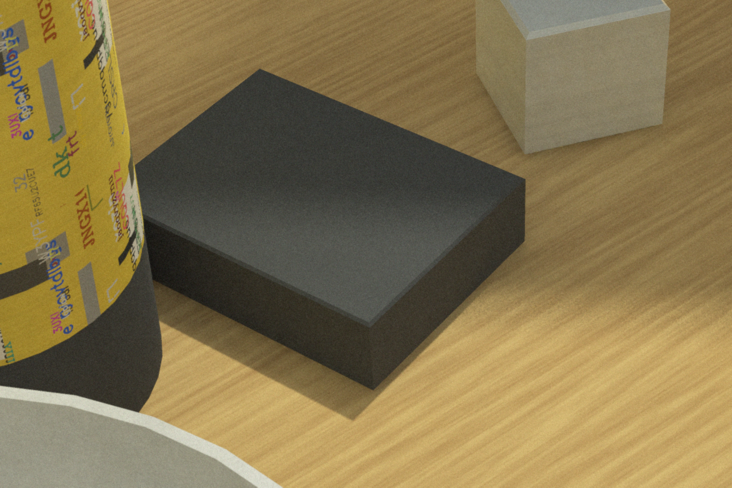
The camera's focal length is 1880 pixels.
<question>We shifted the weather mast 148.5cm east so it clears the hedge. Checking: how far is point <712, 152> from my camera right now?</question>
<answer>54.5cm</answer>
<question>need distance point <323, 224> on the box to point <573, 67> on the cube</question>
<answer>9.1cm</answer>
